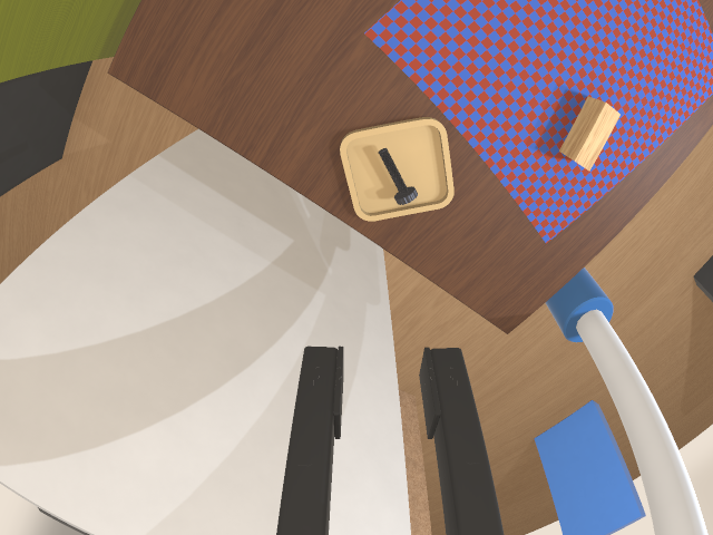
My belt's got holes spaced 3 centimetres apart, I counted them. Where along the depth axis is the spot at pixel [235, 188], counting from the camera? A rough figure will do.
81 centimetres.
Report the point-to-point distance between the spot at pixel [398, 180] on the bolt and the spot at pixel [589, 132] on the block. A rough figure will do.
21 centimetres.
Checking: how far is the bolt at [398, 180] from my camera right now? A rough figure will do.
36 centimetres.
